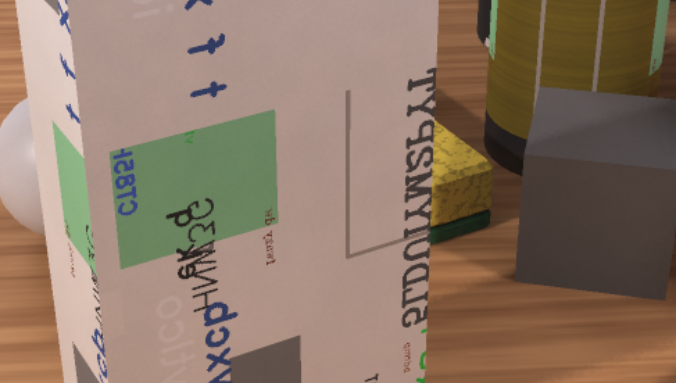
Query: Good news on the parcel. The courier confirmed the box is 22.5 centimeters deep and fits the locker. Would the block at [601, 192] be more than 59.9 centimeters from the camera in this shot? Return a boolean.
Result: False
